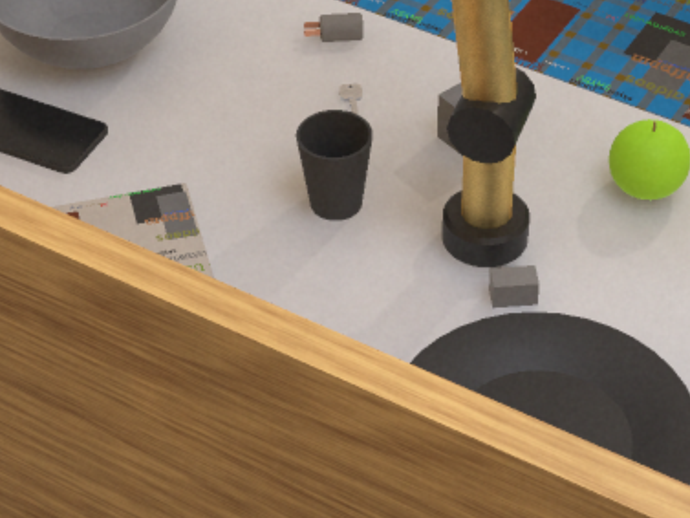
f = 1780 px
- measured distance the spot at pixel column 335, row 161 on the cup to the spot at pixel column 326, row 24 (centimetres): 27.3
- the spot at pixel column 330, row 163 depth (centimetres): 153.1
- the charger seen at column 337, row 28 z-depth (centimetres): 175.8
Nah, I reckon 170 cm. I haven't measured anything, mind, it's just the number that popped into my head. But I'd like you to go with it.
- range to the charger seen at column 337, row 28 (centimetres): 175.8
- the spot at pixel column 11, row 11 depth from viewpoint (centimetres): 177.1
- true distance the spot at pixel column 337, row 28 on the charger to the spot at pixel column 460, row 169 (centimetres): 22
